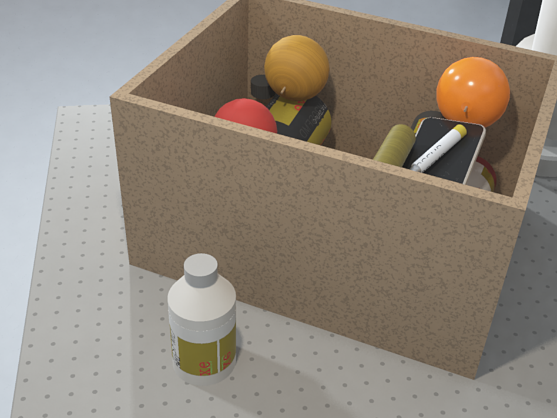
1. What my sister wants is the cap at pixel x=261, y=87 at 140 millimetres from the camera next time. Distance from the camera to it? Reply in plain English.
The depth is 949 millimetres.
